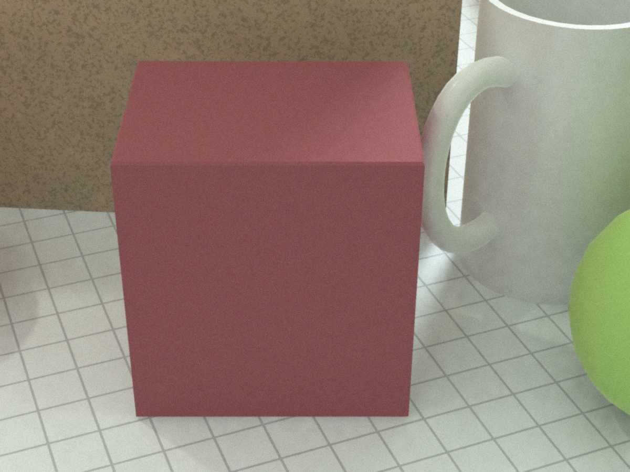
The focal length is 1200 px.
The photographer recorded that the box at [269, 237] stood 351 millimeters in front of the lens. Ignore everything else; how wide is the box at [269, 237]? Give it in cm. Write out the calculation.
Depth: about 35.1 cm (given)
Endpoints: (117, 238), (419, 238)
Apparent size = 419 - 117 = 302 px
Actual size = depth * apparent size / focal length = 35.1 * 302 / 1200 = 8.8 cm
